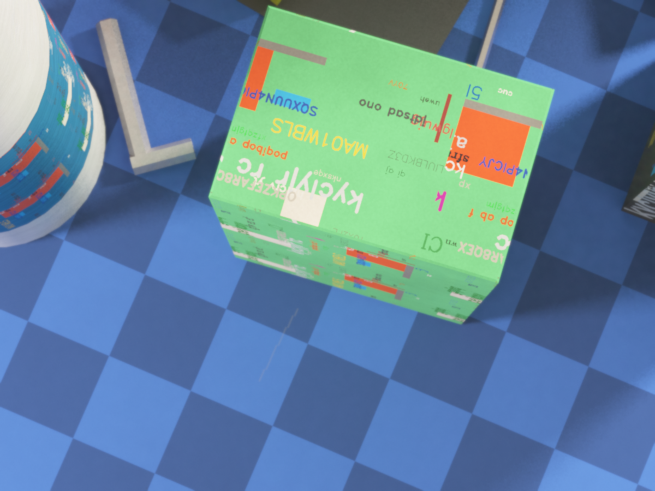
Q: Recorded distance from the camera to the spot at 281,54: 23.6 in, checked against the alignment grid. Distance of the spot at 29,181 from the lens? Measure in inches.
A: Approx. 26.2 in.
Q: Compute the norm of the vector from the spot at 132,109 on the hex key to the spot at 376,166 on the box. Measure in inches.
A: Approx. 7.6 in.
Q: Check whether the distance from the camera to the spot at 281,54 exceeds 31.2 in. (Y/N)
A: N.
